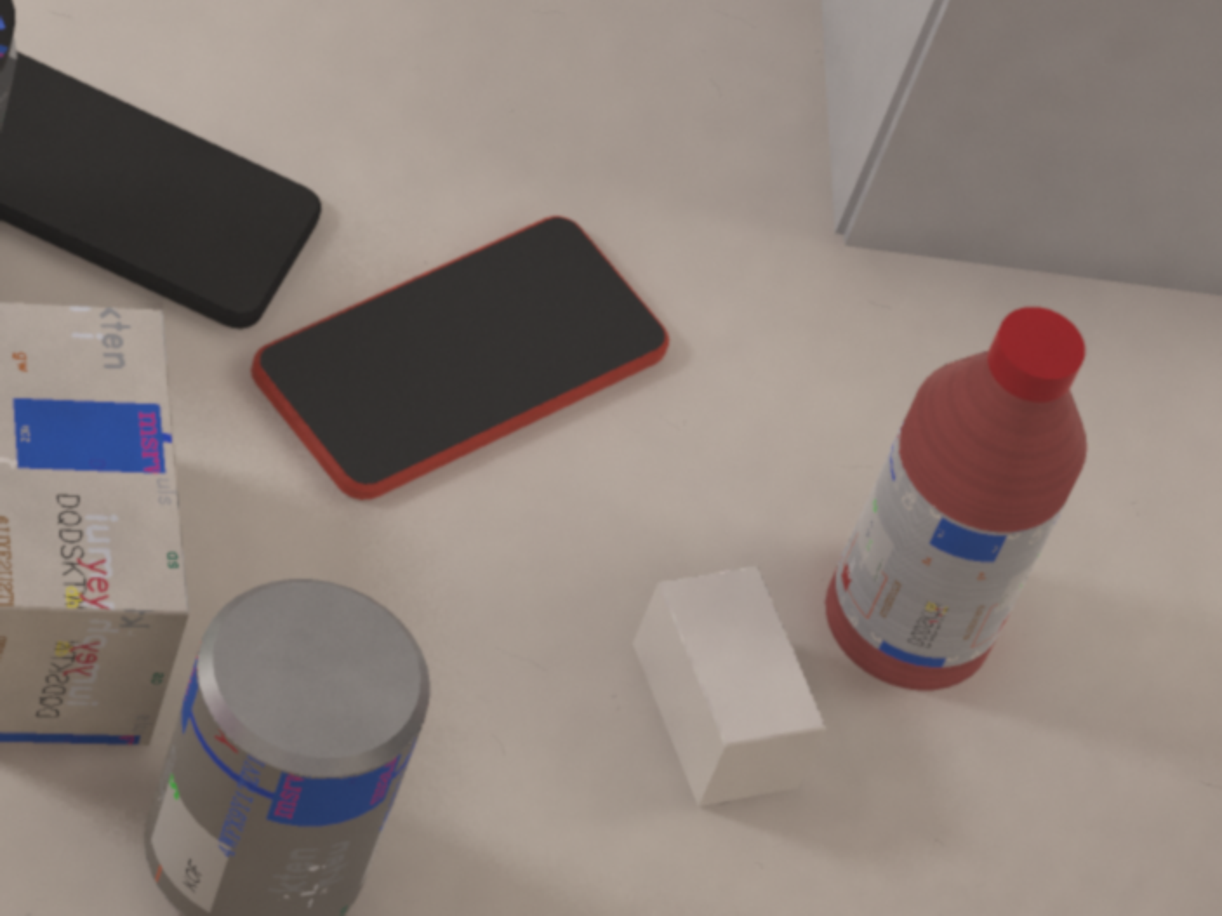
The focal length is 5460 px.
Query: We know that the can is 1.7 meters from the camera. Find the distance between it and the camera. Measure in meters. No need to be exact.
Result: 1.7
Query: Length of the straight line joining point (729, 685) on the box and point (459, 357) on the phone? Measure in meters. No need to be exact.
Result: 0.2
